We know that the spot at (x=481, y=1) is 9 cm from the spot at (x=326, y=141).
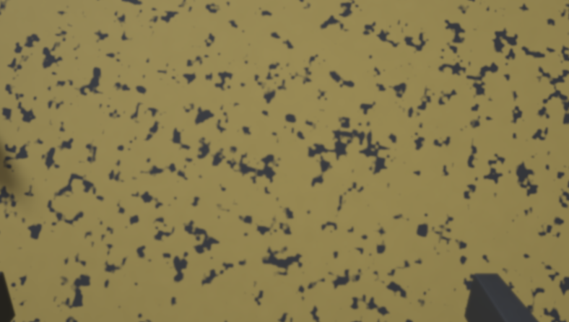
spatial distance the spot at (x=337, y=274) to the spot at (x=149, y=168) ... 9 cm
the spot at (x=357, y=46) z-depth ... 18 cm
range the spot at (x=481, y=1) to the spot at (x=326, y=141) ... 9 cm
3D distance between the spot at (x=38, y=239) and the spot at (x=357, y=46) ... 15 cm
